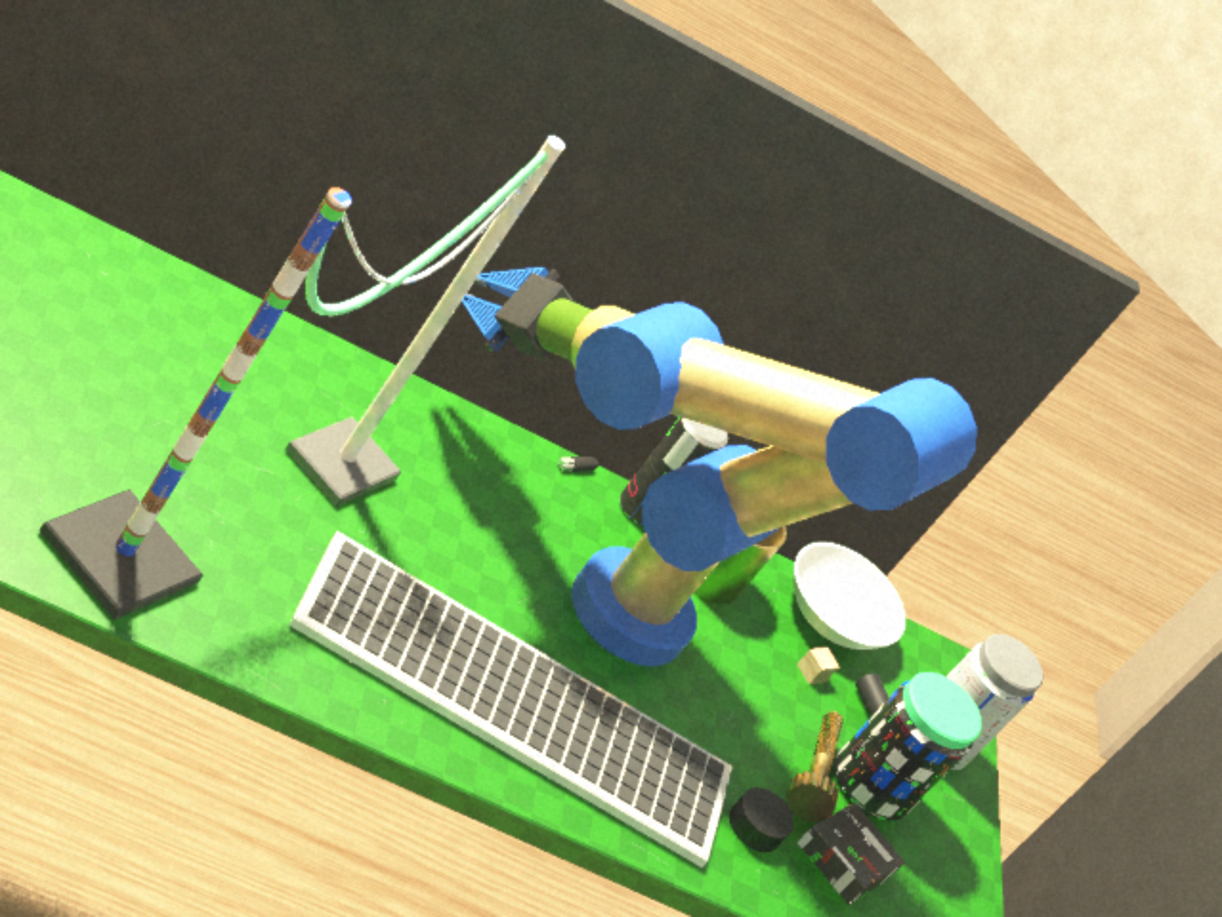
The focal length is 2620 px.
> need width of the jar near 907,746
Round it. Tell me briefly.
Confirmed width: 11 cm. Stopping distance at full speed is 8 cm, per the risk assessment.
11 cm wide.
